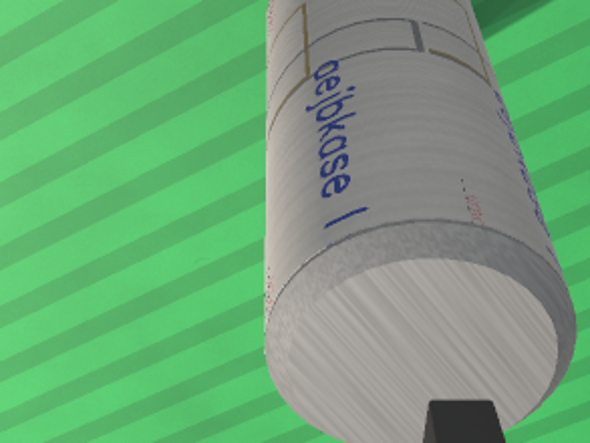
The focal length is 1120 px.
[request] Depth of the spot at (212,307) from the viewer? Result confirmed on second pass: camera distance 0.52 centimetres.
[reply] I think there's been a mix-up: it looks like 36.1 centimetres, not 0.52 centimetres.
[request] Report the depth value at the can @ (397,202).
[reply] ~18.3 centimetres
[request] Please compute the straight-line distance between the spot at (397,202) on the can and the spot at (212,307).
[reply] ~18.5 centimetres
